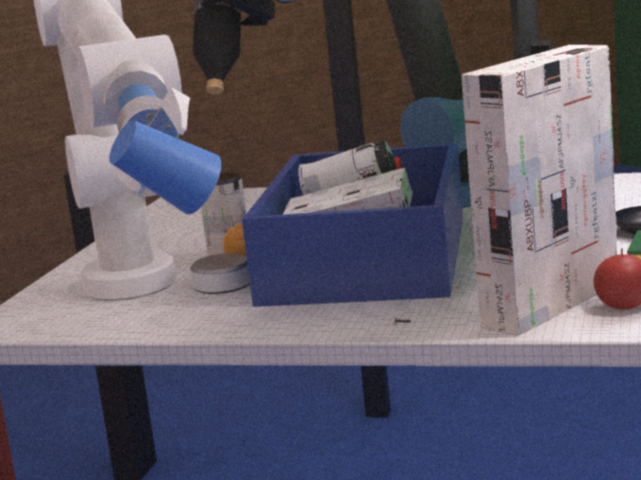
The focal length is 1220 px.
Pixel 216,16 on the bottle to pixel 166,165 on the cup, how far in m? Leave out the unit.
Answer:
1.03
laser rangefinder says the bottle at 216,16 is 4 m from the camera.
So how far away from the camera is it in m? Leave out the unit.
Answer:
4
